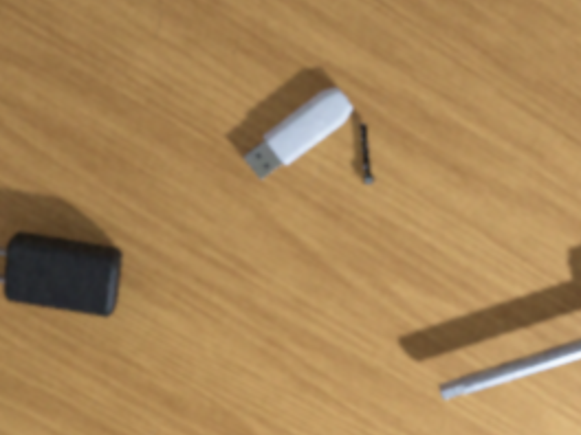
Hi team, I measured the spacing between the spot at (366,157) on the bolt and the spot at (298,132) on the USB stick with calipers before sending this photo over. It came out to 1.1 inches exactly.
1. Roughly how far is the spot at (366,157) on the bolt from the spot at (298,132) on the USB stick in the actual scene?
1.1 inches
